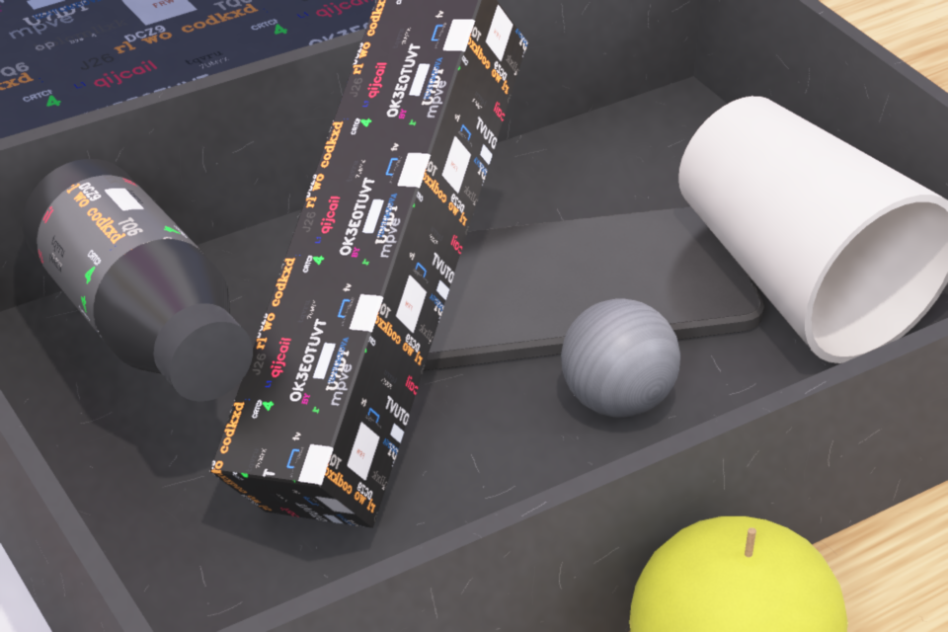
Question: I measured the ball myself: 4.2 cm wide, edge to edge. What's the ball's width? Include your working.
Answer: Real size = 4.2 cm (as stated)
Answer: 4.2 cm
